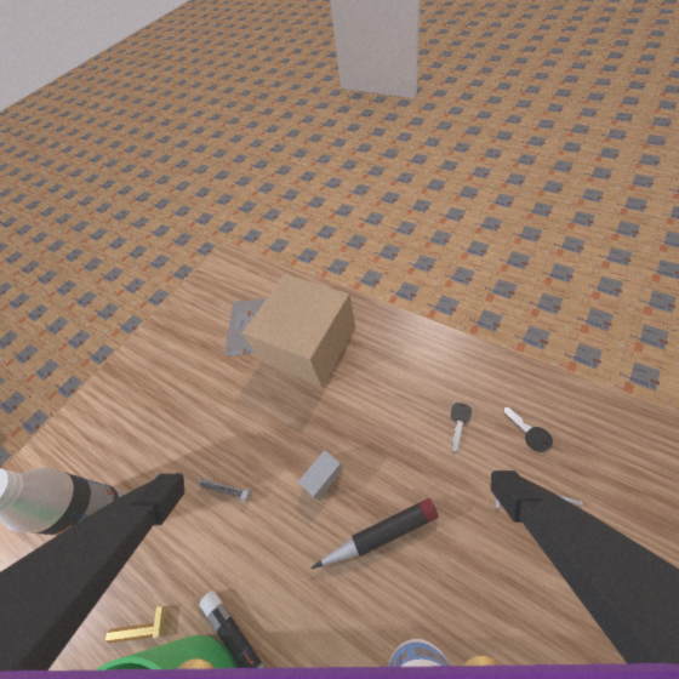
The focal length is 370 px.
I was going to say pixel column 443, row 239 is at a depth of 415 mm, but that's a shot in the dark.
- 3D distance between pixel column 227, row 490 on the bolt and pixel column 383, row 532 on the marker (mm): 157
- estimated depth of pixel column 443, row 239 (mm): 1700
